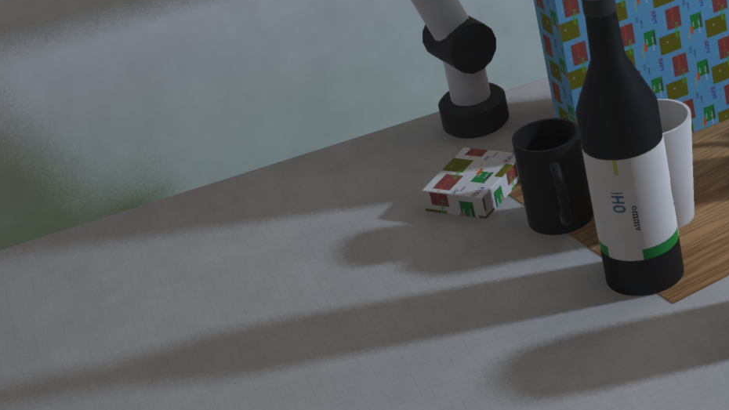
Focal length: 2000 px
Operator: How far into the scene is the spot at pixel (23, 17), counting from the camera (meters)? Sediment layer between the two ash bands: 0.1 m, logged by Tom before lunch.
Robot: 2.31 m.
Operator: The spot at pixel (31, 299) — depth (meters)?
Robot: 2.14 m.
